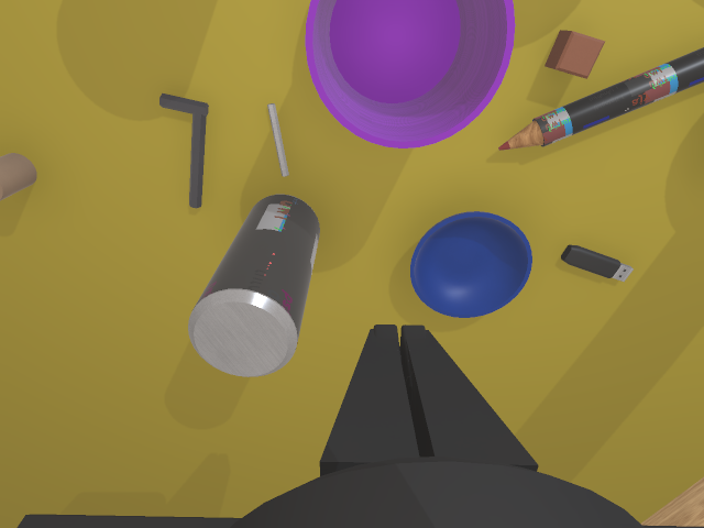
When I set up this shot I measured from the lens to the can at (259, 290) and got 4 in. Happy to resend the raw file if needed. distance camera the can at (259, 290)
The depth of the can at (259, 290) is 4 in.
